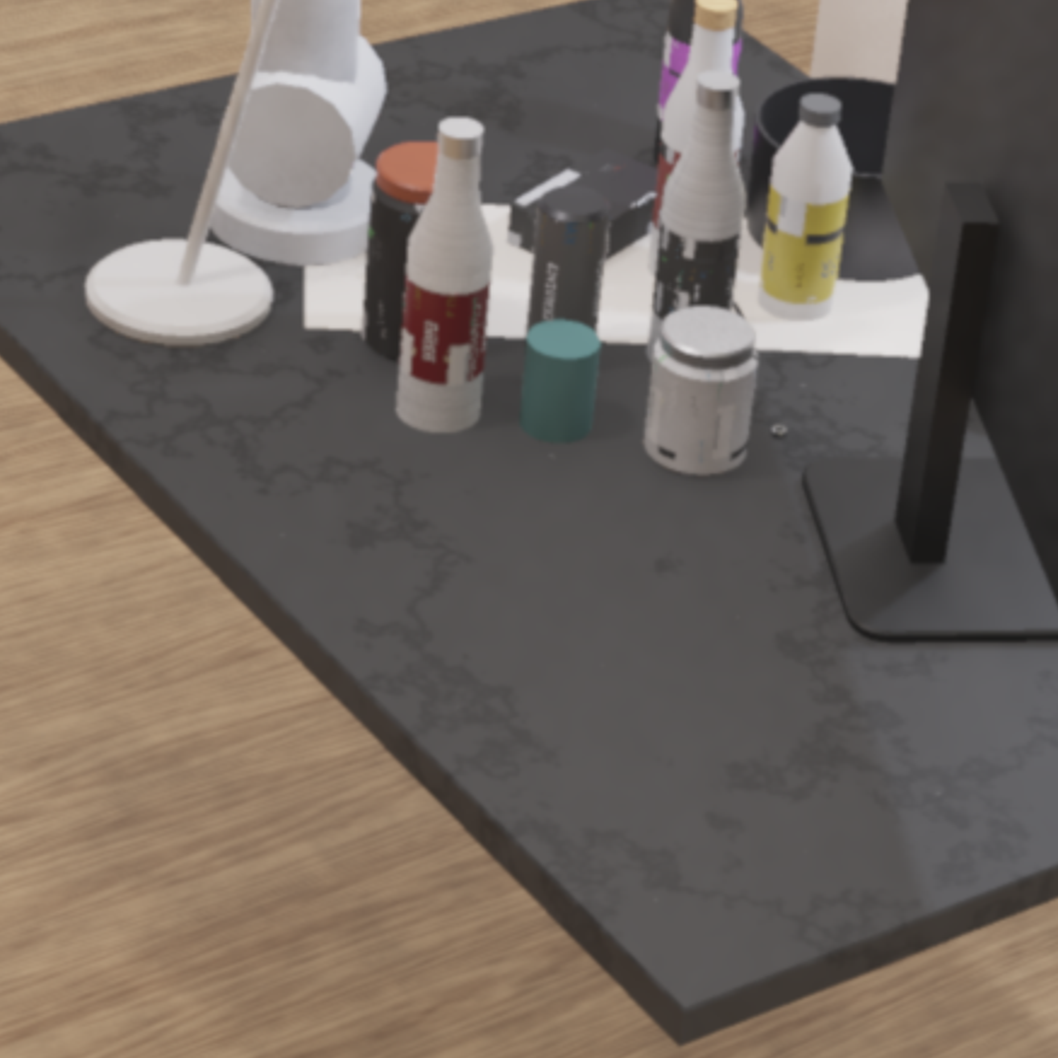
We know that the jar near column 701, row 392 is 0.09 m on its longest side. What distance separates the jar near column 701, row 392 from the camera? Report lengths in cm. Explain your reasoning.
Physical size ≈ 9.0 cm, as given
Opposite edges: (691, 475), (712, 307)
Size in the image = √((712 - 691)² + (475 - 307)²) = 169 px
Focal length ≈ 4000 px
Depth = focal length × physical size / size in the image = 4000 × 9.0 / 169 = 213.0 cm
